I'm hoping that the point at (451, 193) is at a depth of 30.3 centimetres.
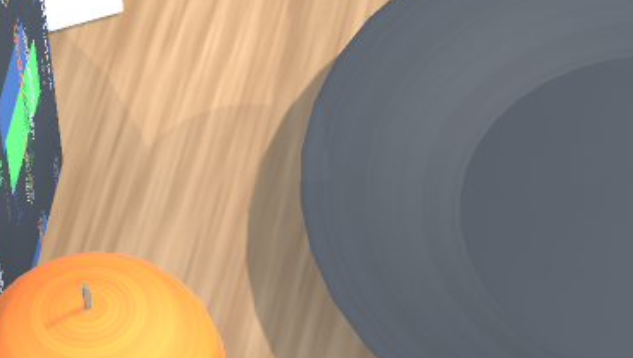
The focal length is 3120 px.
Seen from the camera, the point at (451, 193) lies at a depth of 109.6 centimetres.
